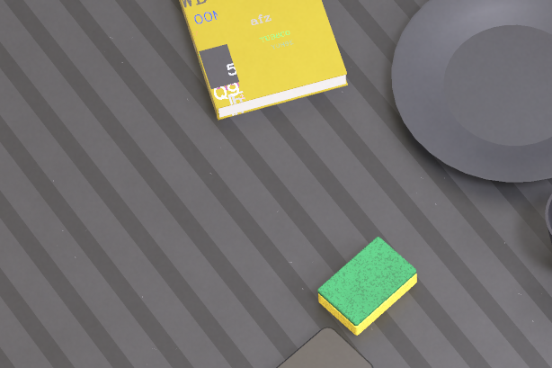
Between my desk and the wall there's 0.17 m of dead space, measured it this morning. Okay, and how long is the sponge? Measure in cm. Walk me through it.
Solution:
Distance: about 282.3 cm
Edges: (334, 315), (400, 255)
Size in the image = sqrt((400 - 334)^2 + (315 - 255)^2) = 89 px
Focal length: about 2830 px
True size = distance * size in the image / focal length = 282.3 * 89 / 2830 = 8.9 cm
